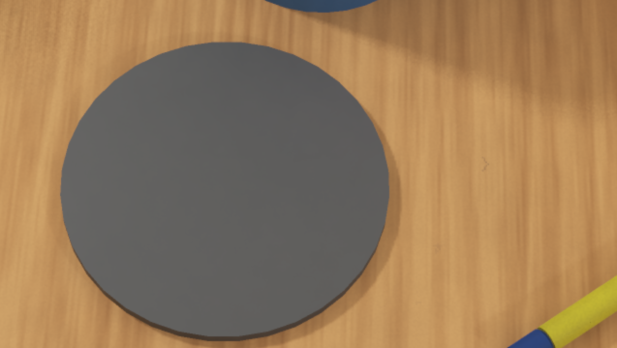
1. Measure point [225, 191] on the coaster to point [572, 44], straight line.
122 millimeters
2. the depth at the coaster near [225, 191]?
491 millimeters
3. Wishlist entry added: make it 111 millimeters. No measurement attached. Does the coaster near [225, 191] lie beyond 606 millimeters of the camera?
No
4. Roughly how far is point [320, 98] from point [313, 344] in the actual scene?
79 millimeters
